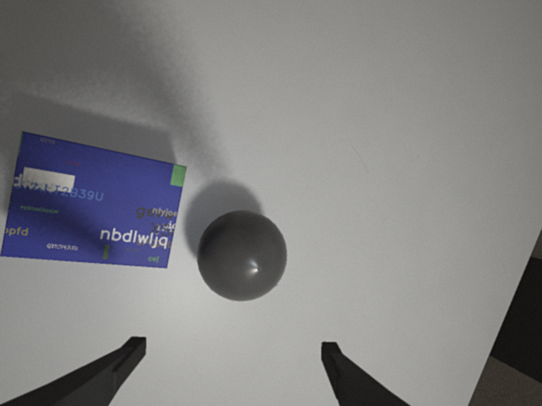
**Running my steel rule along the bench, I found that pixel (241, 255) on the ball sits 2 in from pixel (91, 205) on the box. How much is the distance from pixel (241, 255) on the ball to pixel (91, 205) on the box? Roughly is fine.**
2 in

